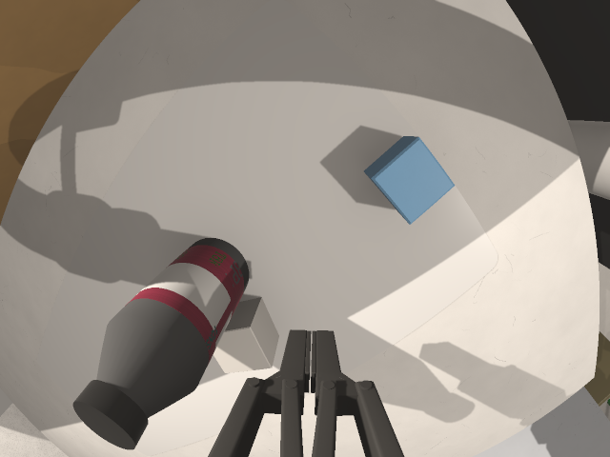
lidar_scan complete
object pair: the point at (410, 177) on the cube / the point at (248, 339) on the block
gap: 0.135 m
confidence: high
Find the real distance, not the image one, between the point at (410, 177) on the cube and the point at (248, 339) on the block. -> 0.135 m.
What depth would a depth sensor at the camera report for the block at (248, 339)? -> 0.172 m.
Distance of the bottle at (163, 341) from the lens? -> 0.099 m.
